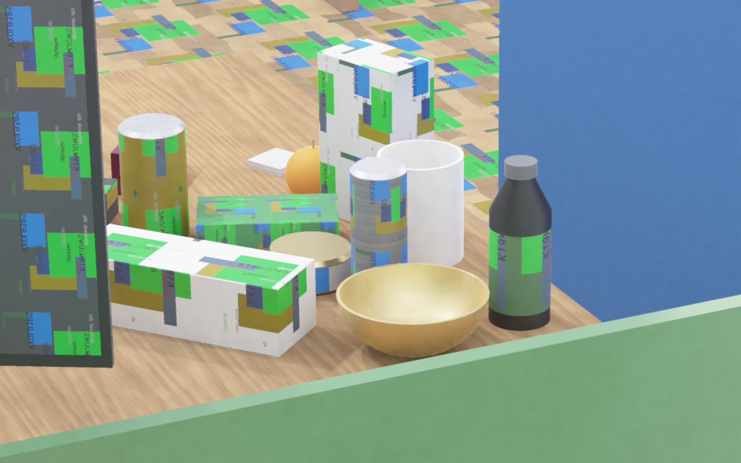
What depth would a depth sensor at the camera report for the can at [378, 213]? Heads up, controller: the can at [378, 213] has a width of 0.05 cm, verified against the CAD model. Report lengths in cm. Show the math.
0.05 cm can't be right, so I'll go by the picture.
Real size ≈ 5.3 cm
Opposite edges: (350, 216), (407, 215)
Size in pixels = sqrt((407 - 350)^2 + (216 - 215)^2) = 57 px
Focal length ≈ 2600 px
Distance = focal length * real size / size in pixels = 2600 * 5.3 / 57 = 241.8 cm
